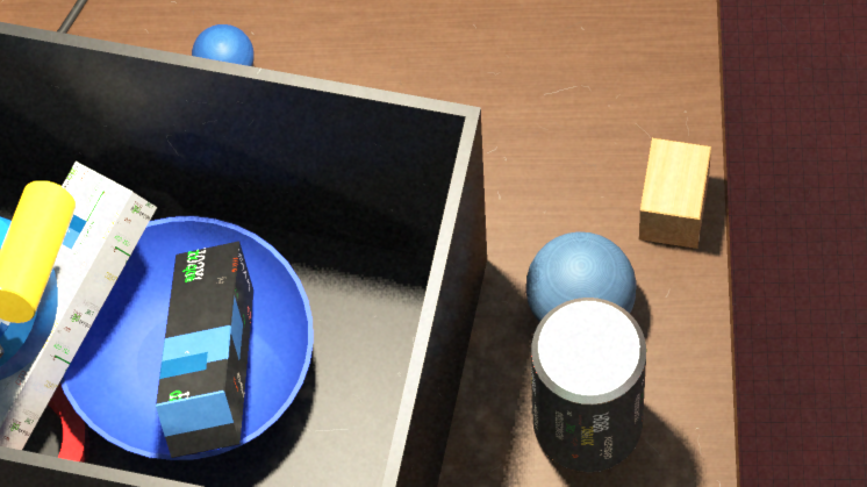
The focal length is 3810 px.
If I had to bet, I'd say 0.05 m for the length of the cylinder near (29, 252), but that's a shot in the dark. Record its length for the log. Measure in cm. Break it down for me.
Depth ≈ 218.9 cm
Opposite edges: (3, 318), (56, 184)
Apparent size = √((56 − 3)² + (318 − 184)²) = 144 px
True size = depth × apparent size / focal length = 218.9 × 144 / 3810 = 8.3 cm
